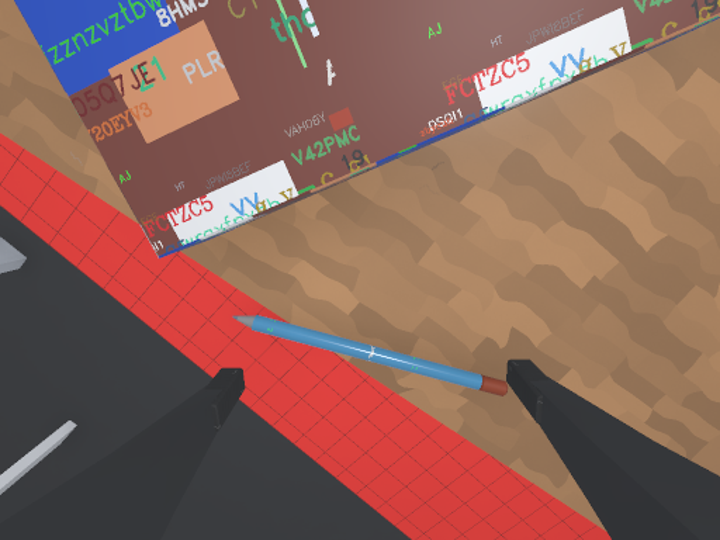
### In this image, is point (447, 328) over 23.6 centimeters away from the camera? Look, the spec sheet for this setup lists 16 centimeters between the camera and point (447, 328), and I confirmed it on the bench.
no

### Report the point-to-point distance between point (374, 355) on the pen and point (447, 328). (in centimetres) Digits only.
3.5

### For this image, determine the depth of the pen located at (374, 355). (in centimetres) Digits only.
15.7

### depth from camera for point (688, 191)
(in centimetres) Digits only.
14.2

